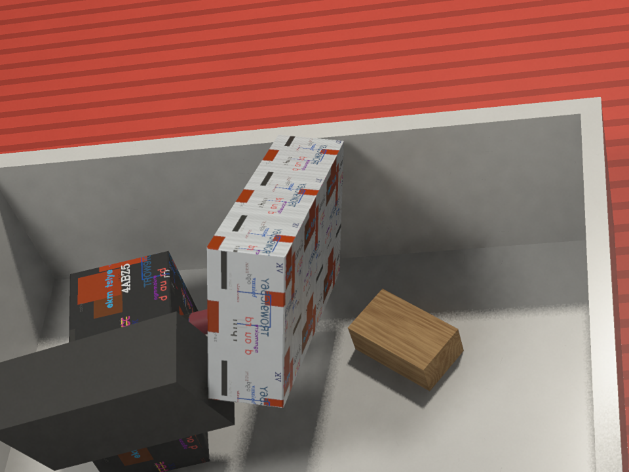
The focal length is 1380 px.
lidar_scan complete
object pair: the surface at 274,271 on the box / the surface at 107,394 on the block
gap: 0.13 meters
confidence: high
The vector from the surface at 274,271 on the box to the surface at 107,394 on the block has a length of 0.13 meters.
